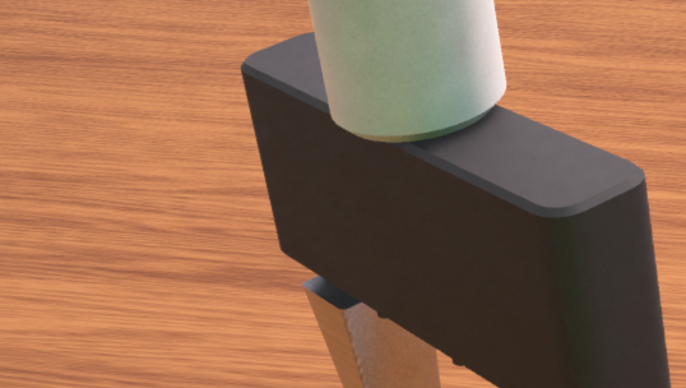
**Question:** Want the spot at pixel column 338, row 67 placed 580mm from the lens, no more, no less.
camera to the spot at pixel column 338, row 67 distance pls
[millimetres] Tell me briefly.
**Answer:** Looks like 431mm.

